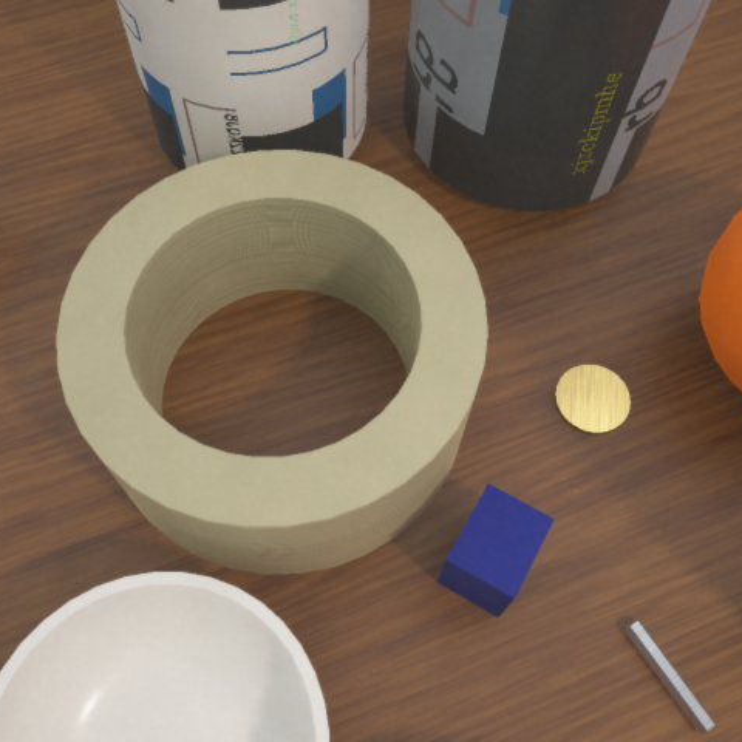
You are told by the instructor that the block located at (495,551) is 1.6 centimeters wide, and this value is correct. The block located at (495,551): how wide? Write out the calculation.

Real span ≈ 1.6 cm (given)
Answer: 1.6 cm
